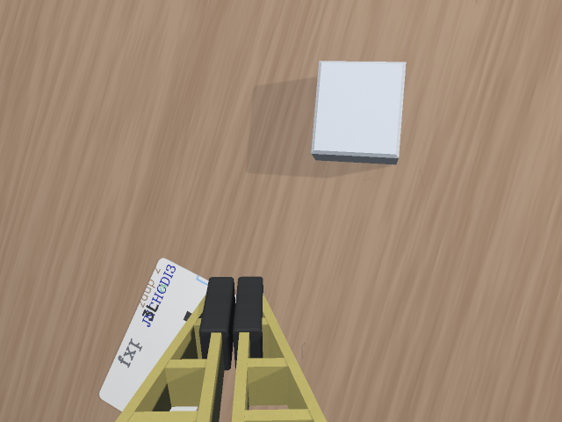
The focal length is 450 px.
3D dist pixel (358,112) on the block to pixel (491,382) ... 14.2 cm
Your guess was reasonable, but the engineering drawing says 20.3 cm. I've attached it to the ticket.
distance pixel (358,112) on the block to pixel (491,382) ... 20.3 cm
